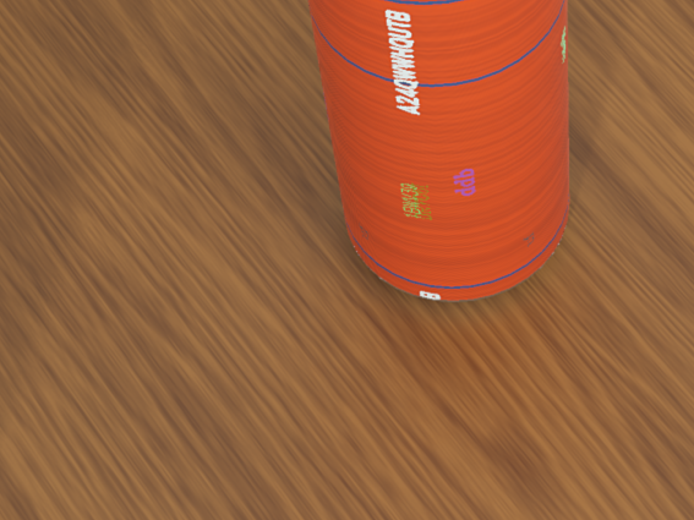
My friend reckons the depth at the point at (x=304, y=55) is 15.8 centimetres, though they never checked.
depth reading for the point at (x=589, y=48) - 55 centimetres
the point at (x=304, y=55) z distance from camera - 55.7 centimetres
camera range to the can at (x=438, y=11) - 41.9 centimetres
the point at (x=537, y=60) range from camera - 44.6 centimetres
